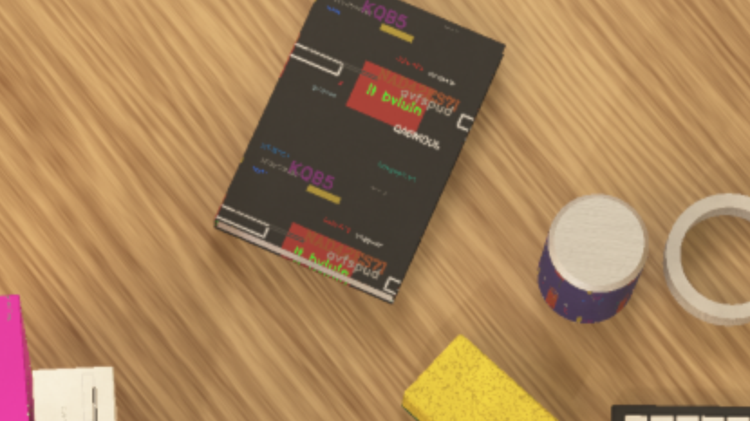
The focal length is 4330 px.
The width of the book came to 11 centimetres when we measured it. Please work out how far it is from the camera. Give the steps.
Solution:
True size = 11.0 cm, as given
Opposite edges: (272, 97), (449, 176)
Size in pixels = √((449 − 272)² + (176 − 97)²) = 194 px
Distance = focal length × true size ÷ size in pixels = 4330 × 11.0 ÷ 194 = 245.5 cm
